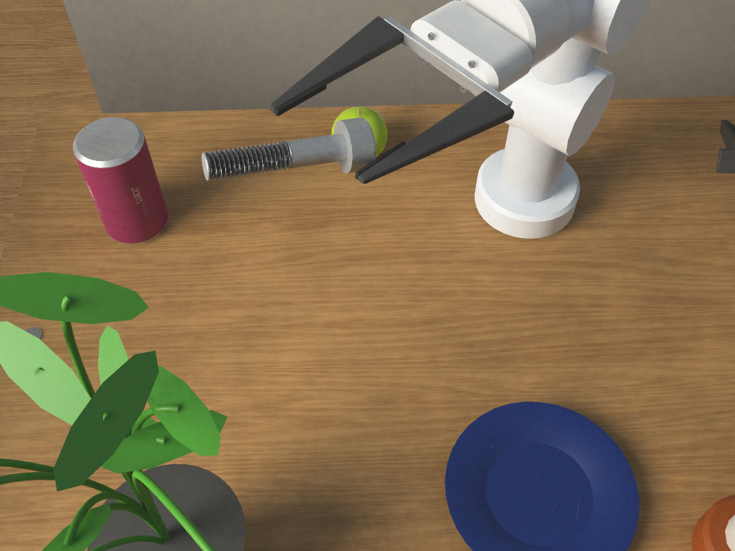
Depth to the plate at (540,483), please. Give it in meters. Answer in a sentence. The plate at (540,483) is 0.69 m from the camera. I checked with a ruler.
That's 0.69 m.

